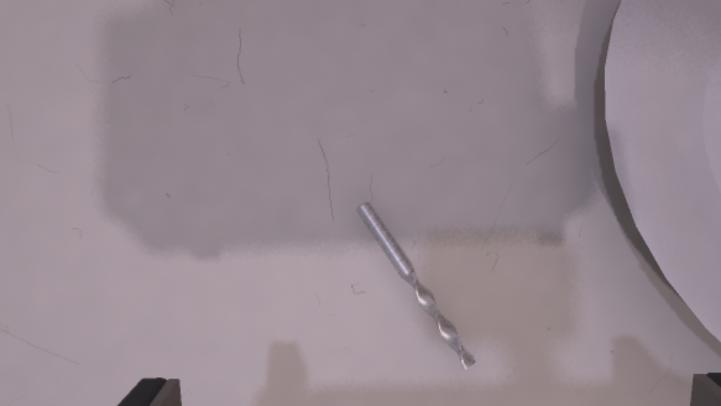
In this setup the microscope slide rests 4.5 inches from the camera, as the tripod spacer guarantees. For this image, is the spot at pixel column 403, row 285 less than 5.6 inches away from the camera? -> No.
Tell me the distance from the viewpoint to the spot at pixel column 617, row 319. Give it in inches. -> Roughly 7.7 inches from the viewpoint.
